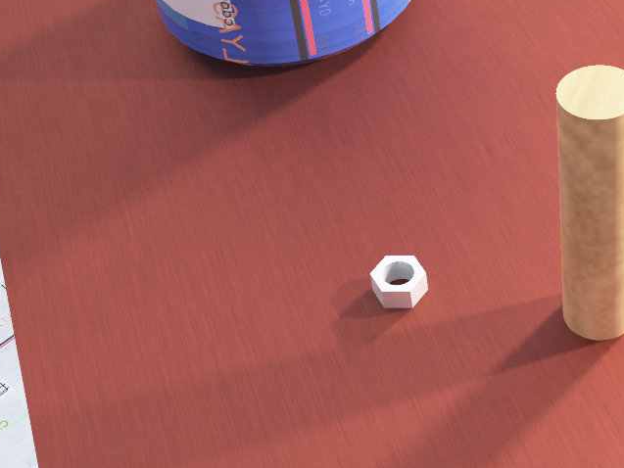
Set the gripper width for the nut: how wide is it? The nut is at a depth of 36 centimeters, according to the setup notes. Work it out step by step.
Depth ≈ 36.0 cm (given)
Edges: (371, 281), (426, 281)
Size in the image = 426 - 371 = 55 px
Focal length ≈ 1470 px
True size = depth * size in the image / focal length = 36.0 * 55 / 1470 = 1.3 cm
